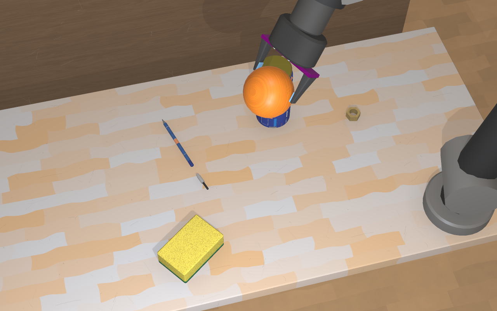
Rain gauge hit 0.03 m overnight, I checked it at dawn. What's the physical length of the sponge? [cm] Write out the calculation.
Depth ≈ 140.4 cm
Endpoints: (169, 270), (211, 226)
Size in the image = √((211 − 169)² + (270 − 226)²) = 61 px
Focal length ≈ 780 px
Actual size = depth × size in the image ÷ focal length = 140.4 × 61 ÷ 780 = 11.0 cm
